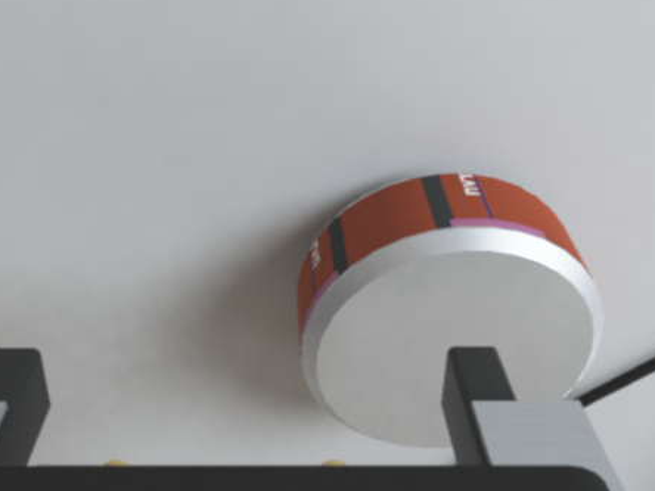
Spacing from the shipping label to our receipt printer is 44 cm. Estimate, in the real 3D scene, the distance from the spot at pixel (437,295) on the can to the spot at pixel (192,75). 8.5 cm.
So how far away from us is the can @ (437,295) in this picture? 20.8 cm.
